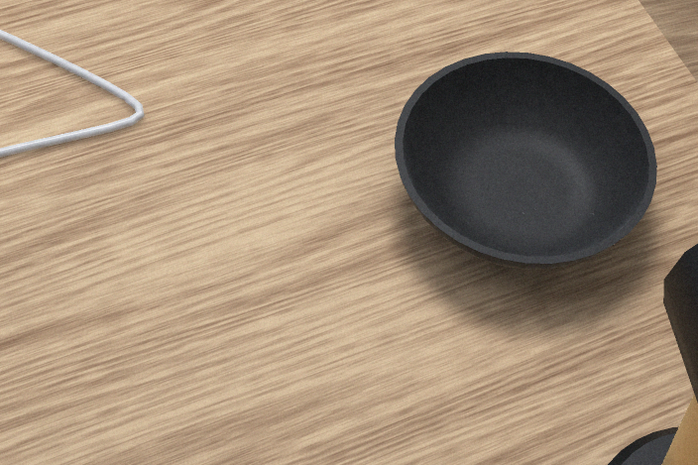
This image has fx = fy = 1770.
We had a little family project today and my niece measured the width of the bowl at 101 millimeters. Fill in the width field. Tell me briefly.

101 millimeters

